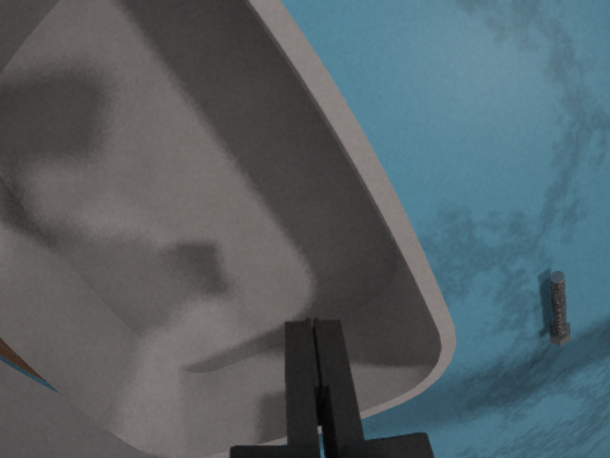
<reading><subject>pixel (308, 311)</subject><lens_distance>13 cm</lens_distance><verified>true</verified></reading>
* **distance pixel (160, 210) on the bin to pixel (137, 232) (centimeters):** 1.3
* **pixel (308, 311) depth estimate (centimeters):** 13
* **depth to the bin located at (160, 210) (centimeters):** 10.9
